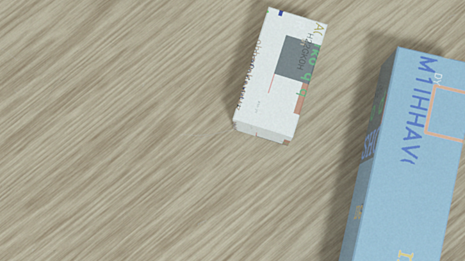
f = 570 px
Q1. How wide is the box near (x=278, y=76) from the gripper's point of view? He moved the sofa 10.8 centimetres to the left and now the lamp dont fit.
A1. 3.3 centimetres.

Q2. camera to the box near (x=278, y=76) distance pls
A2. 30.7 centimetres.

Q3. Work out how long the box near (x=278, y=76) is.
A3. 7 centimetres.

